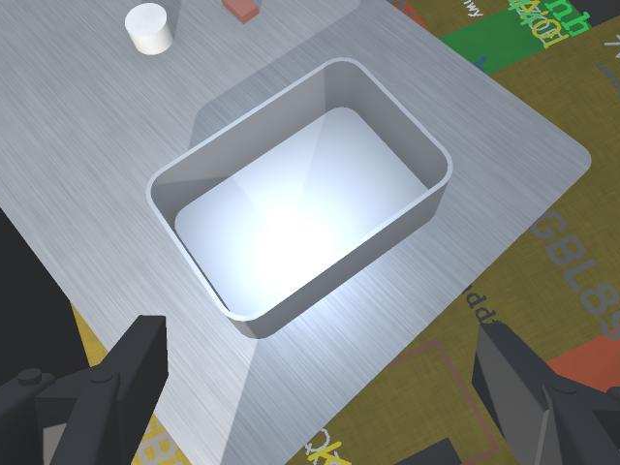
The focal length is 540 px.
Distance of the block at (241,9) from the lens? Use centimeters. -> about 57 cm
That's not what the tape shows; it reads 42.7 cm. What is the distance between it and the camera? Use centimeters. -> 42.7 cm
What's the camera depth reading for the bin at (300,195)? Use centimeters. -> about 37.2 cm
